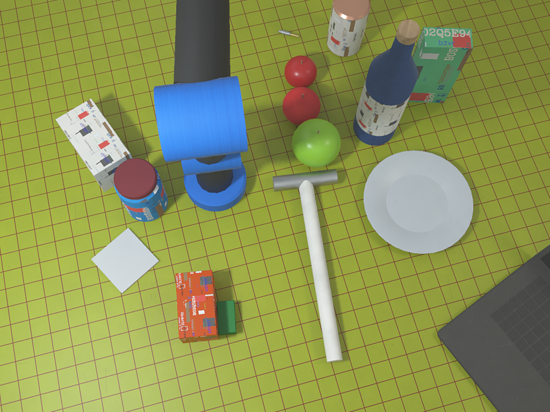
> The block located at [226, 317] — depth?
104.7 centimeters from the camera.
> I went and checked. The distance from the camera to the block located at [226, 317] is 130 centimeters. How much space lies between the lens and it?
You said it's 130 centimeters.
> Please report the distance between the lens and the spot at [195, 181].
137.8 centimeters.
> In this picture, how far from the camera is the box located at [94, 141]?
The camera is 134.8 centimeters from the box located at [94, 141].
